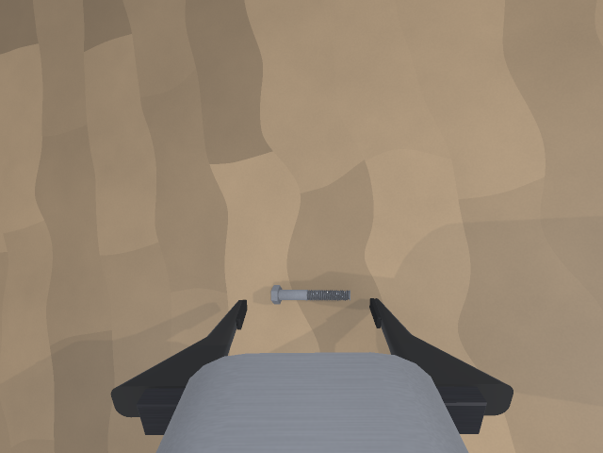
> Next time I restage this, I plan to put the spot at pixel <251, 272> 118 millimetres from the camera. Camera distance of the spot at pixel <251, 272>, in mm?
147 mm, roughly.
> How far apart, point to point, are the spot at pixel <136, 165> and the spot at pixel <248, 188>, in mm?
Looks like 72 mm.
